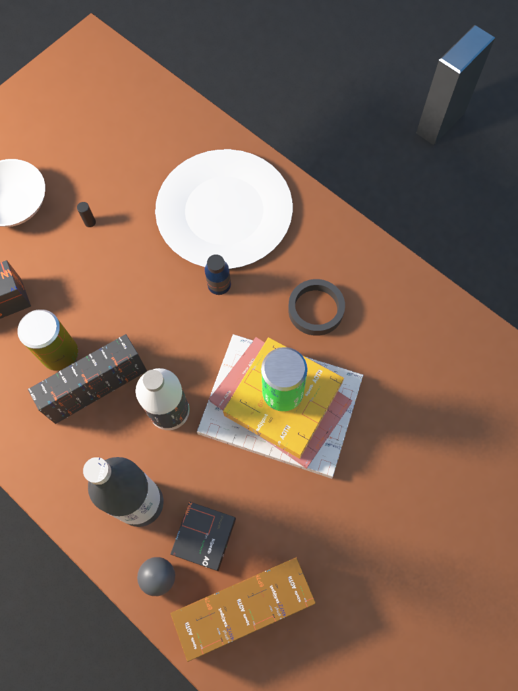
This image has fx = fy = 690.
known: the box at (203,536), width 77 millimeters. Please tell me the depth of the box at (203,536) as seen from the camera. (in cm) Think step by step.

Actual span = 7.7 cm (from the question)
Edges: (179, 528), (227, 544)
Span in the image = sqrt((227 - 179)**2 + (544 - 528)**2) = 51 px
Distance = focal length * actual span / span in the image = 690 * 7.7 / 51 = 104.2 cm
